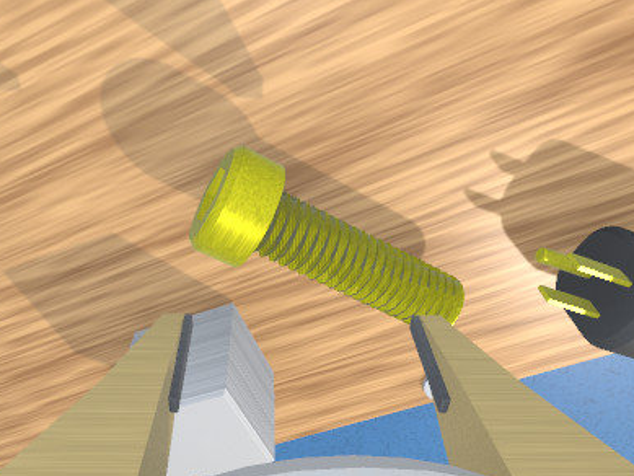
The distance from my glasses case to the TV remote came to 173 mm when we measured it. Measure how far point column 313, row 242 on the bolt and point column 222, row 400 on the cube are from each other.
54 mm
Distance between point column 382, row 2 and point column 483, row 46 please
29 mm
